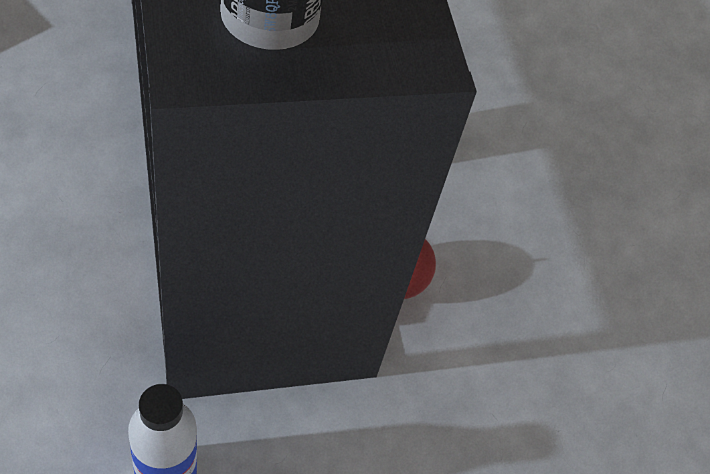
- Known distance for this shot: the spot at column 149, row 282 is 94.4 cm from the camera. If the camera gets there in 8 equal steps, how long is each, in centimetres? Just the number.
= 11.8
